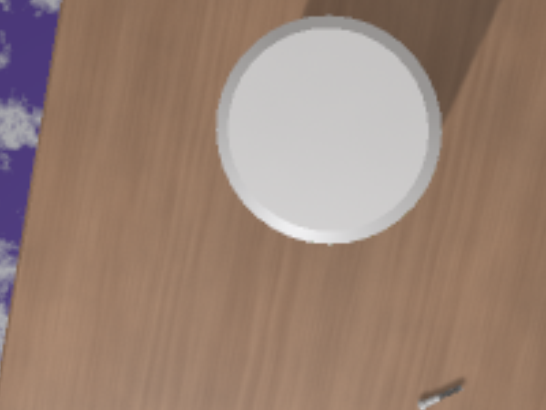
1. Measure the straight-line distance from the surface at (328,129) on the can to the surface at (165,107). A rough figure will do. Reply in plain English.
Around 14 cm.
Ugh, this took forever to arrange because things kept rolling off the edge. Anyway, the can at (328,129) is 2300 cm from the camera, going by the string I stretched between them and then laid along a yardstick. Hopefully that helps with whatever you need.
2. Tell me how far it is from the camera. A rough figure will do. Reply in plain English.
It looks closer to 30 cm, so I'd double-check that 2300 cm.
